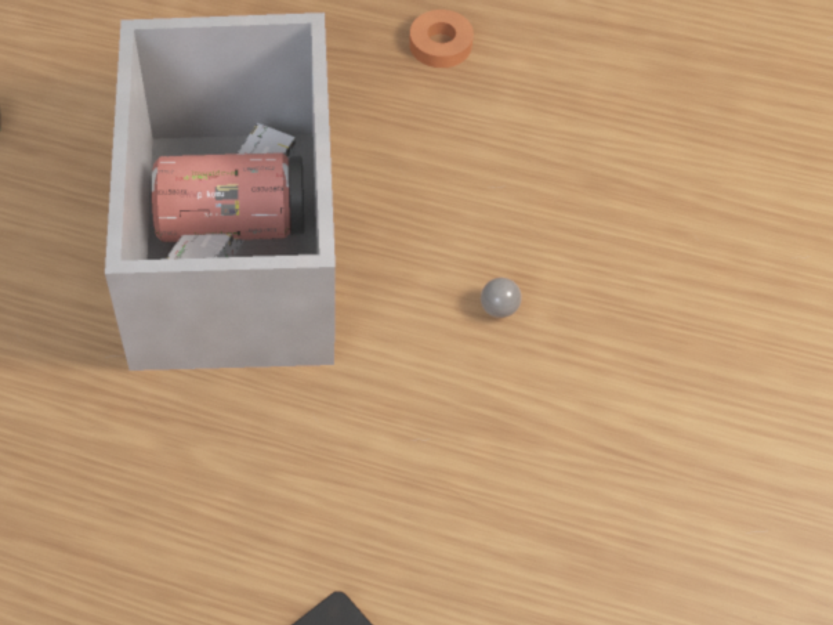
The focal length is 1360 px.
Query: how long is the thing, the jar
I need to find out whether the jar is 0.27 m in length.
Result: 0.15 m
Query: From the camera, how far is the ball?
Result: 1.31 m
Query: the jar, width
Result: 0.08 m
